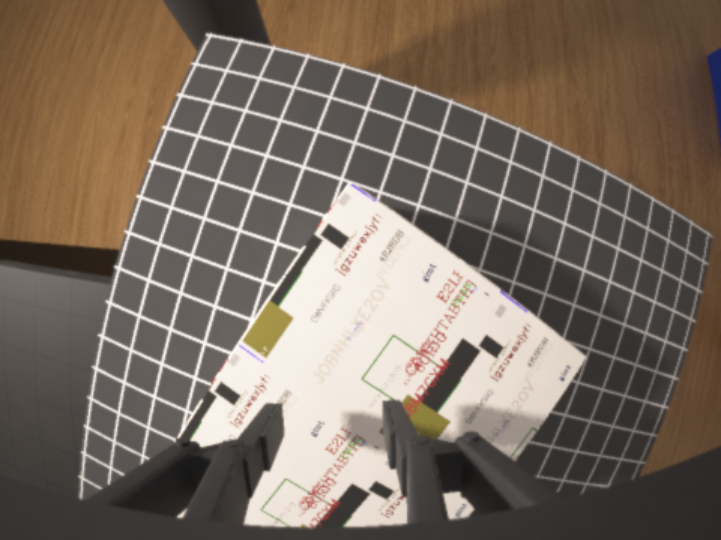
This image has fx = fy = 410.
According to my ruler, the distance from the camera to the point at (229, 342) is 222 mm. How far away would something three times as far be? 666 mm.
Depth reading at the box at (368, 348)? About 168 mm.
